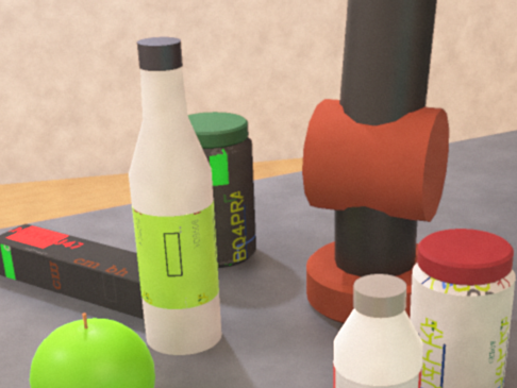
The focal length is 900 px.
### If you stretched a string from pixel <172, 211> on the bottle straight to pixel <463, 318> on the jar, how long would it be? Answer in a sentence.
Measured point to point, pixel <172, 211> on the bottle and pixel <463, 318> on the jar are 219 mm apart.

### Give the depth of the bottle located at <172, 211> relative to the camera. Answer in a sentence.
The distance between the lens and the bottle located at <172, 211> is 639 mm.

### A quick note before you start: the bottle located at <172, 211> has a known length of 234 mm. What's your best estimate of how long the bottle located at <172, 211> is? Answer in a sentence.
The overall length of the bottle located at <172, 211> works out to 234 mm.

